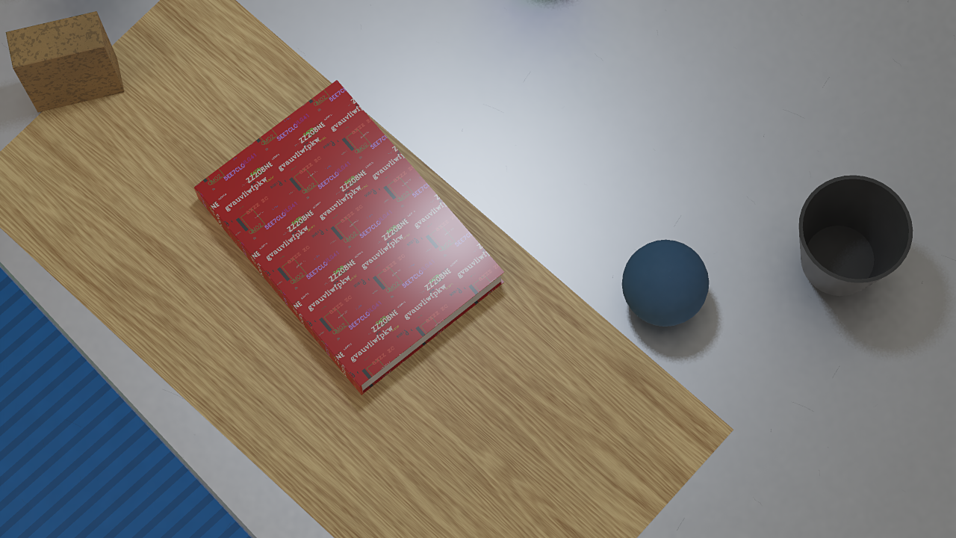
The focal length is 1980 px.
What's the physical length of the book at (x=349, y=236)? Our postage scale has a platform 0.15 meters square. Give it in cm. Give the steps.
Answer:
Distance ≈ 155.2 cm
Opposite edges: (266, 133), (435, 336)
Span in the image = sqrt((435 - 266)^2 + (336 - 133)^2) = 264 px
Real span = distance * span in the image / focal length = 155.2 * 264 / 1980 = 20.7 cm
